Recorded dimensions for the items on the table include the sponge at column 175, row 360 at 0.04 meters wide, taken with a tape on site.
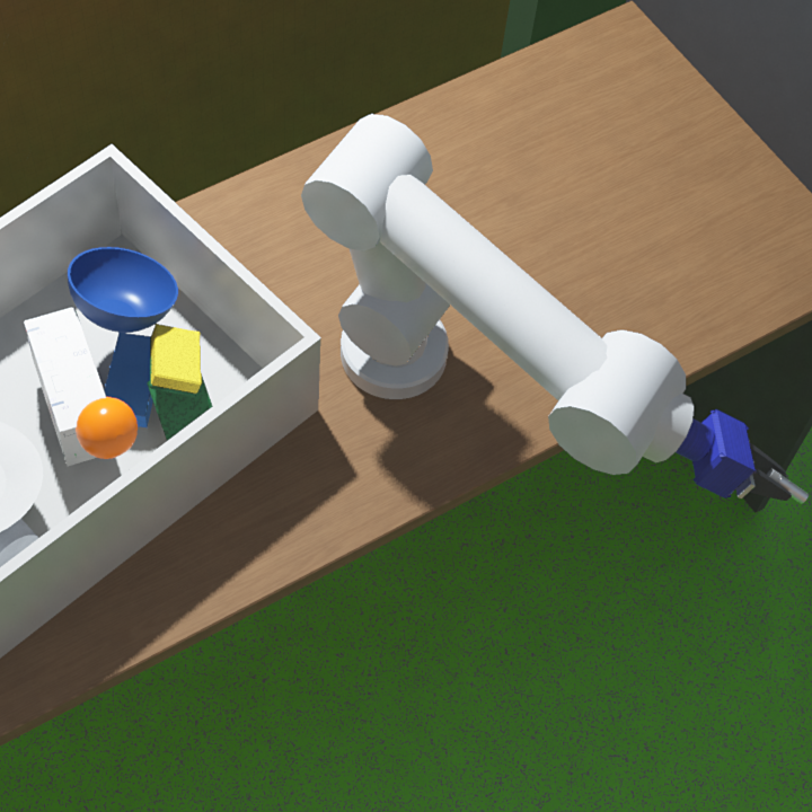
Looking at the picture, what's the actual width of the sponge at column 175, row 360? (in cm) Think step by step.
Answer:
Real size ≈ 4.0 cm (as stated)
No estimate is needed, so the answer is 4.0 cm.
